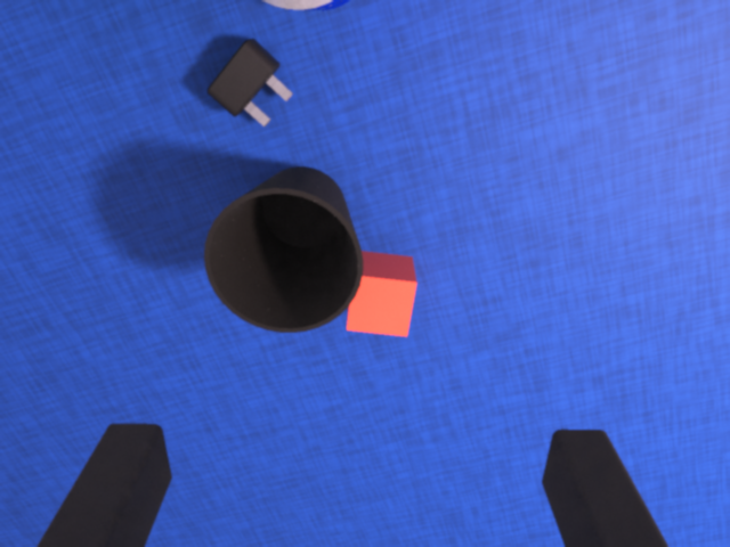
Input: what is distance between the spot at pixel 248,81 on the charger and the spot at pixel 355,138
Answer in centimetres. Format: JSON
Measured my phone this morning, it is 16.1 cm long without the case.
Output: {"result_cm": 7.9}
